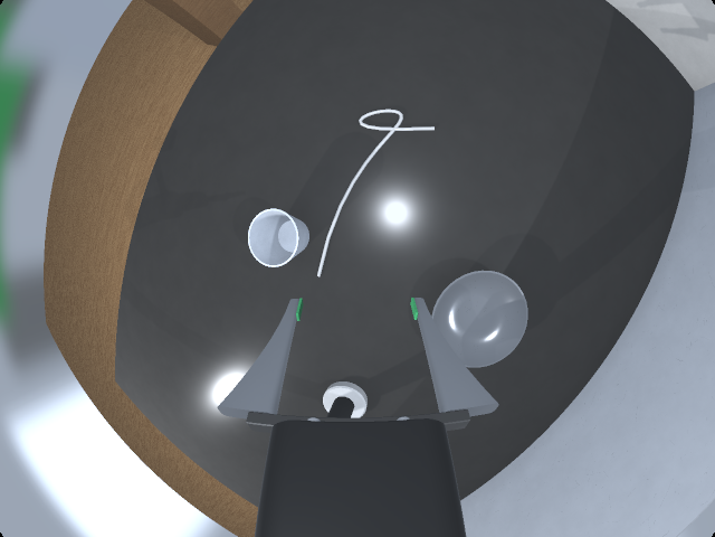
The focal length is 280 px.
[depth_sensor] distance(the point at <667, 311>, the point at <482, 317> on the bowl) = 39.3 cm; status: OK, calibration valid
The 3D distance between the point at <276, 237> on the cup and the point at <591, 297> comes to 59.1 cm.
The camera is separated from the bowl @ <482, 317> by 42.5 cm.
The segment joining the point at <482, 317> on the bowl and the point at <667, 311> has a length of 39.3 cm.
